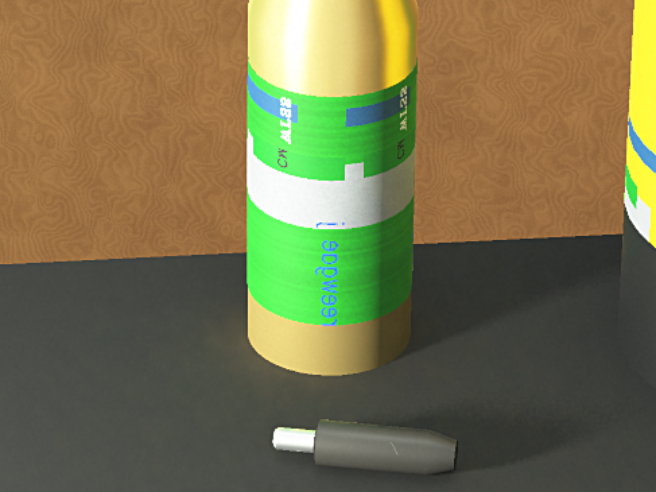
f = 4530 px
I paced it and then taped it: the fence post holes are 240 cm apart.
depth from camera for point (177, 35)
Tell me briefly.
About 197.3 cm from the camera.

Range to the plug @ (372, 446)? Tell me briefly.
110.8 cm.

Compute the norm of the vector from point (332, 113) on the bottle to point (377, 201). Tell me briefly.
~2.9 cm

